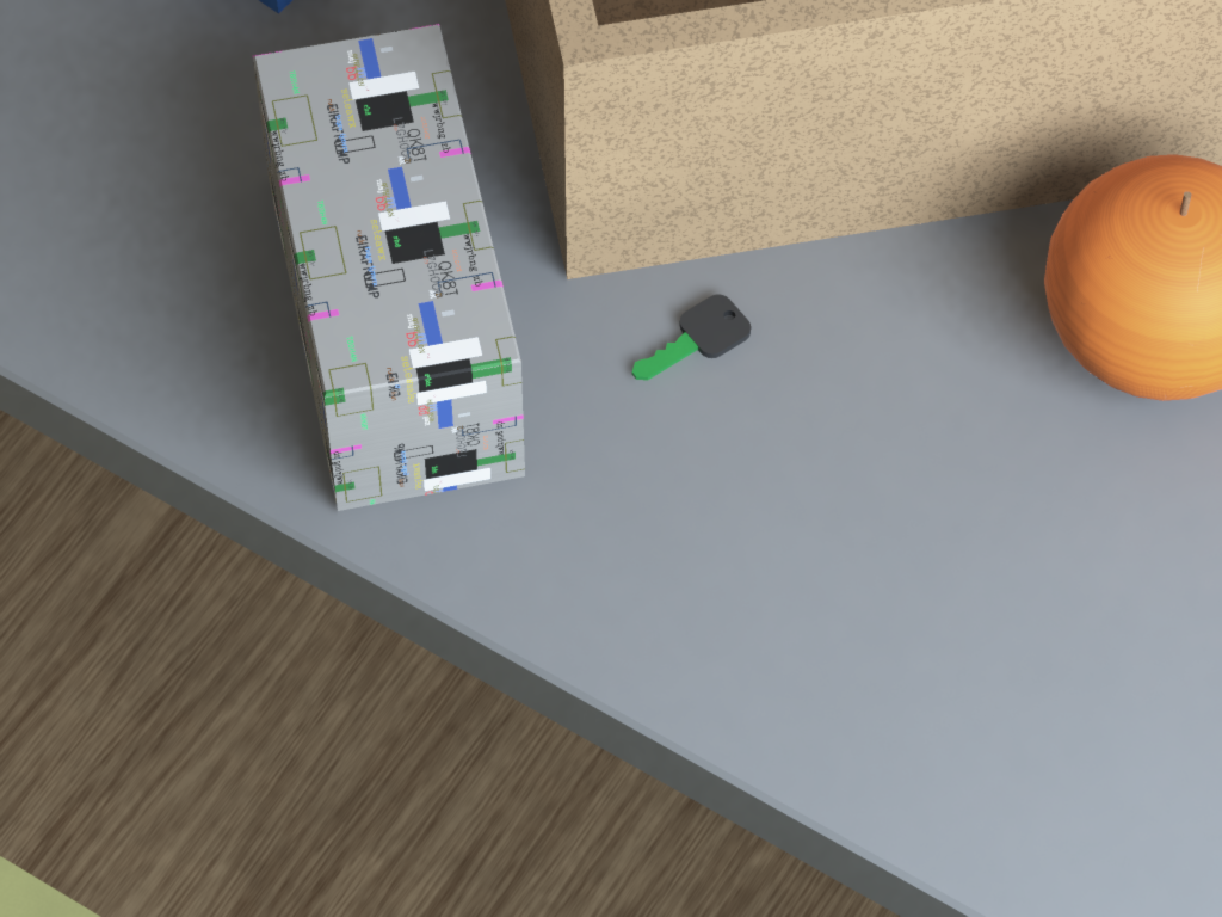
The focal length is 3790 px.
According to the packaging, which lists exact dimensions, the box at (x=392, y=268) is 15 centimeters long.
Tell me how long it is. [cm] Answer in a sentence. It's 15 centimeters long.
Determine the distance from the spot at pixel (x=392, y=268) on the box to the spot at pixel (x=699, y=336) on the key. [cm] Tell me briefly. 12 centimeters
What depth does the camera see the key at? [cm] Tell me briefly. Depth: 126 centimeters.
